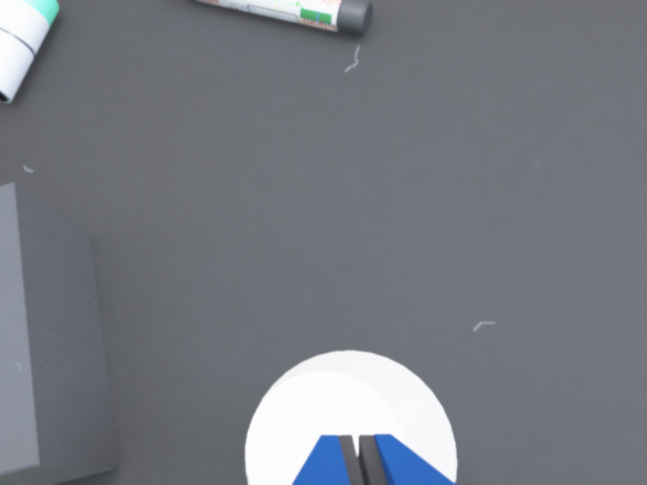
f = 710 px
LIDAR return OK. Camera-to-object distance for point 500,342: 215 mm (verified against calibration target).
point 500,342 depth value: 215 mm
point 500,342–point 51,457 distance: 131 mm
